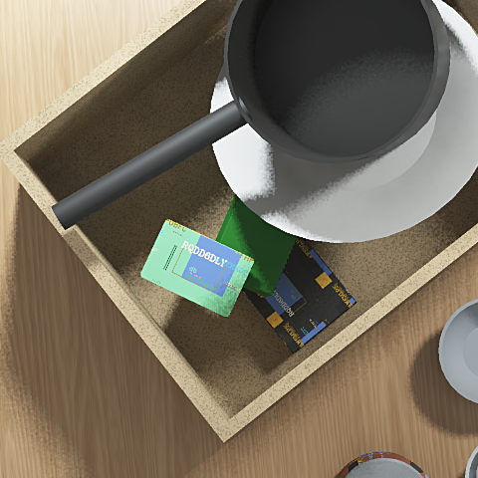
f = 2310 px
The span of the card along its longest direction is 0.08 metres.
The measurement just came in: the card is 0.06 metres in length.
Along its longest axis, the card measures 0.06 metres.
